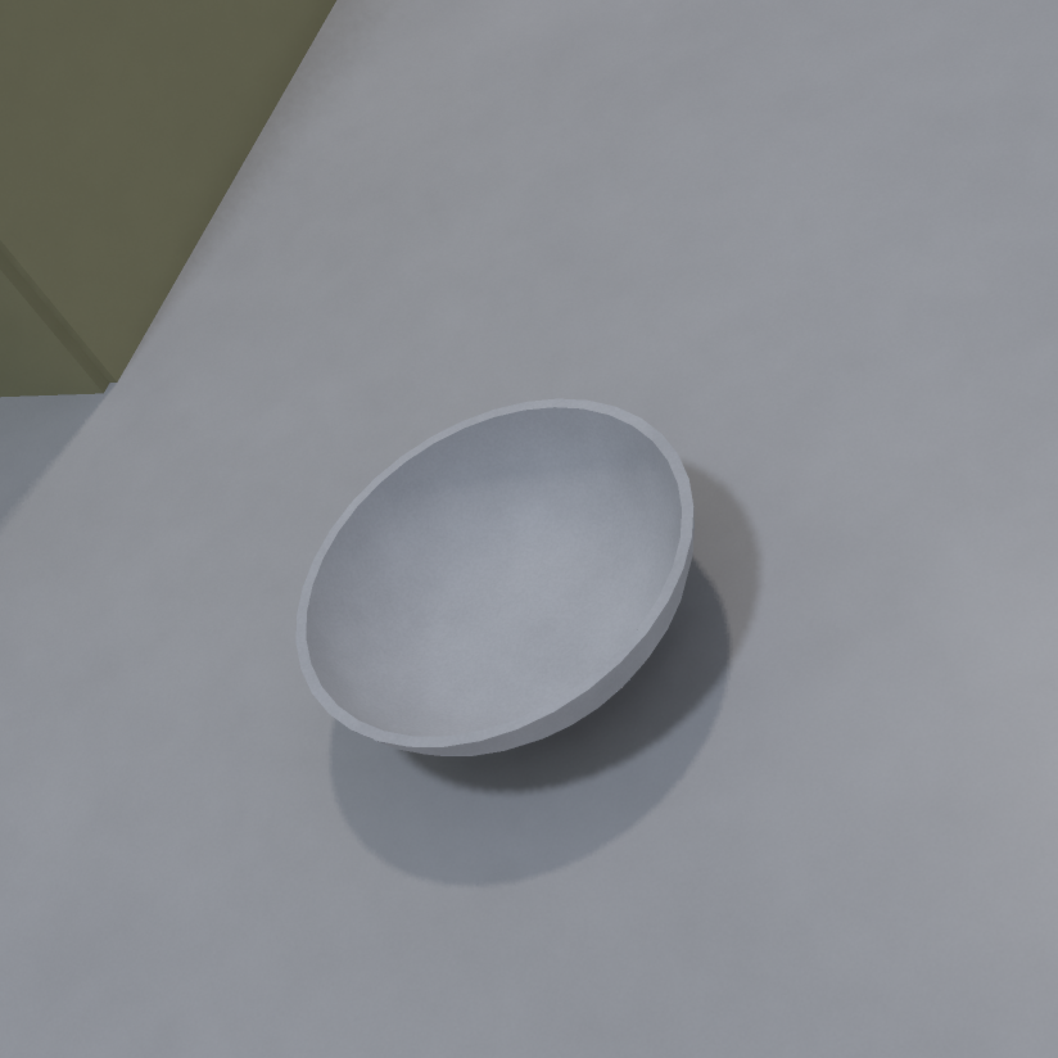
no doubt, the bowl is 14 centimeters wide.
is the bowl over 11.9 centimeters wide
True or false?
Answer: true
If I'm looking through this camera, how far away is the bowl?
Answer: 66.9 centimeters
